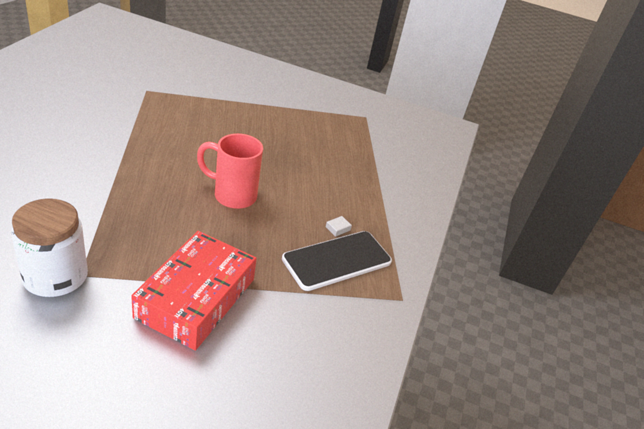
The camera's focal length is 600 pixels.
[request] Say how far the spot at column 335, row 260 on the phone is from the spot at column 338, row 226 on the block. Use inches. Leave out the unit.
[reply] 3
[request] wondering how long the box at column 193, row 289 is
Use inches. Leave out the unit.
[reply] 6
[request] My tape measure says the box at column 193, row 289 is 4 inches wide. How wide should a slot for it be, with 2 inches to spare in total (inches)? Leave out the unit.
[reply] 6
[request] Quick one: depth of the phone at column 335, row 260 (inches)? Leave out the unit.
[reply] 34
